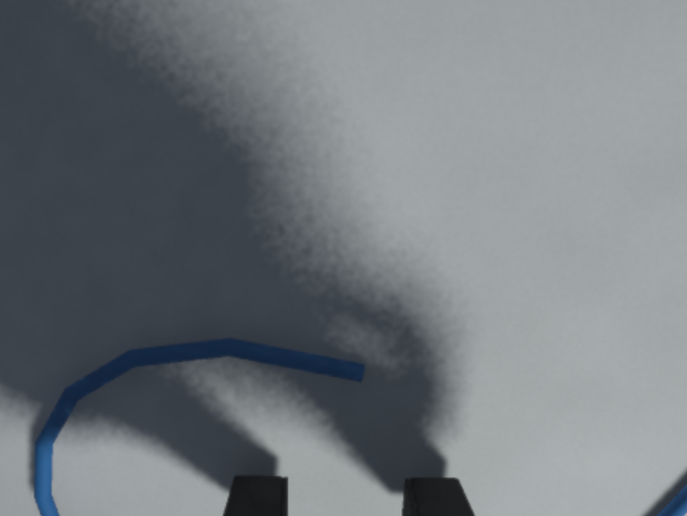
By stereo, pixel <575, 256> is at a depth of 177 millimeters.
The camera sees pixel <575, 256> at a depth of 177 millimeters.
